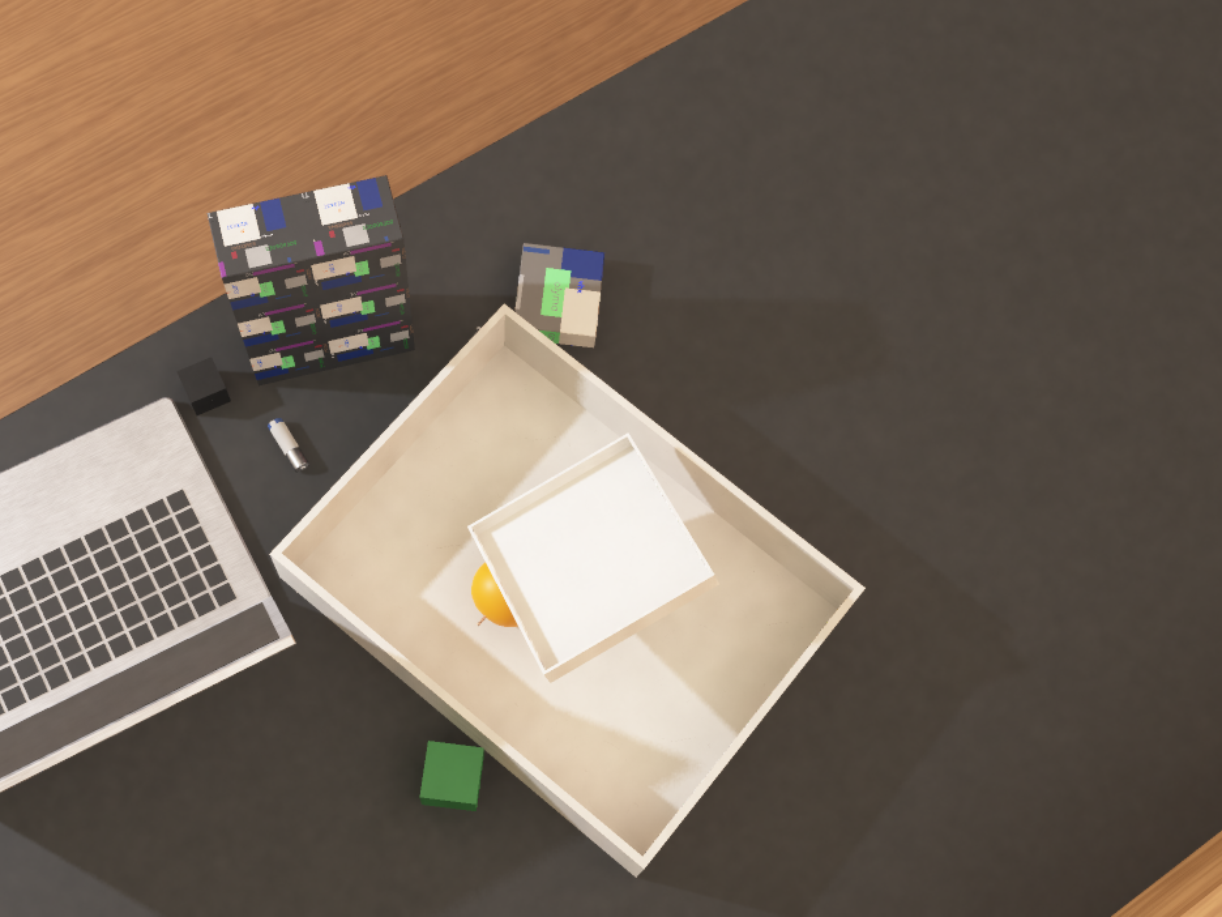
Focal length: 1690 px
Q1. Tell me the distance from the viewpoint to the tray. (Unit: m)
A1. 1.4 meters

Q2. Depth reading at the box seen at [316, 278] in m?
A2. 1.36 meters

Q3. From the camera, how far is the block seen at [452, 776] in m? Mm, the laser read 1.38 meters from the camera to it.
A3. 1.38 meters

